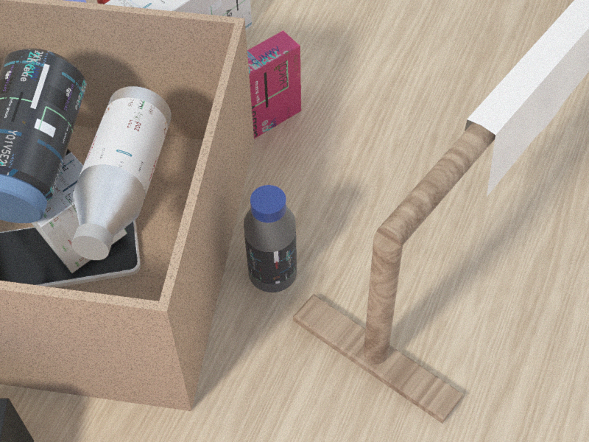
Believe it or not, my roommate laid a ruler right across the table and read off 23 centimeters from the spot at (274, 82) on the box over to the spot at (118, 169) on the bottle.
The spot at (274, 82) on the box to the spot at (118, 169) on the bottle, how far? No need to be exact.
Straight line: 23 centimeters.
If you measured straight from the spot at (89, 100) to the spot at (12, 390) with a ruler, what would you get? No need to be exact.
31 centimeters
